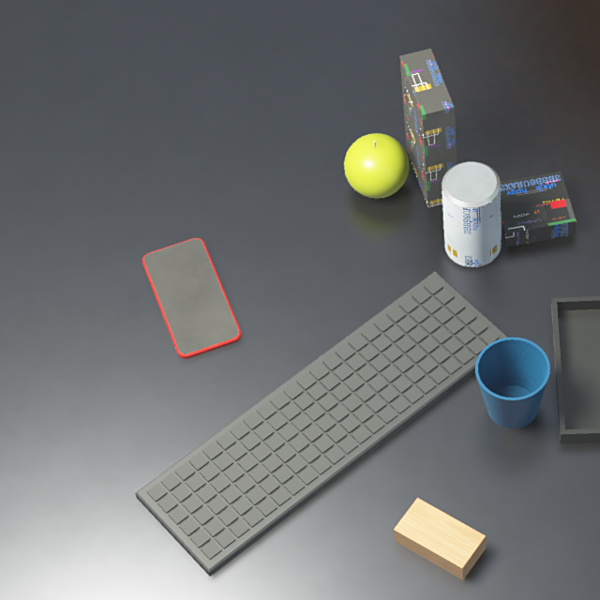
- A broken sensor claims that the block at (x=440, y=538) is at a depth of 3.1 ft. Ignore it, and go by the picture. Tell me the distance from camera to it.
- around 7.2 ft
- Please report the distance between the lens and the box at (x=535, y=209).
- around 8 ft
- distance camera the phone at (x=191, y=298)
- around 7.9 ft
